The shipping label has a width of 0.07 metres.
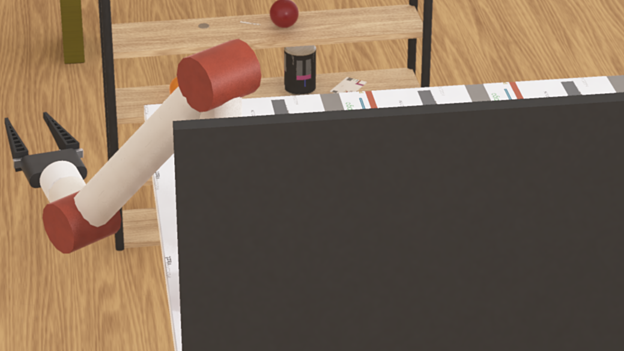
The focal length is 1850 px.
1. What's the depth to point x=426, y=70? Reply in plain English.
Maybe 4.24 metres.
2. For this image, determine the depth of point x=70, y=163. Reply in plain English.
I'd estimate 2.67 metres.
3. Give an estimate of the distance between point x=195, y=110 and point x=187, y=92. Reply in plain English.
About 0.03 metres, straight-line.
